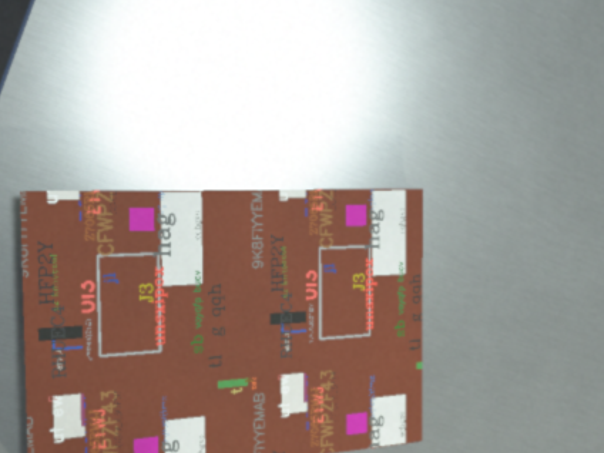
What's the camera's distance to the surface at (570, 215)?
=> Estimated at 44.4 centimetres.
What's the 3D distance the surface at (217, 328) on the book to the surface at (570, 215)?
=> 24 centimetres
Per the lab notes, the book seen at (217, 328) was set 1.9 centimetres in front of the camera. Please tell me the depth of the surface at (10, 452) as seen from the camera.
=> Roughly 33.5 centimetres.
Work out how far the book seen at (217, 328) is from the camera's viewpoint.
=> That 1.9 centimetres doesn't fit this picture. I'd estimate 35.4 centimetres.
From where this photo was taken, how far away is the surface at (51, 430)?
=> Depth: 32.8 centimetres.
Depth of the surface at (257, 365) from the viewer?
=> It's 36.2 centimetres away.
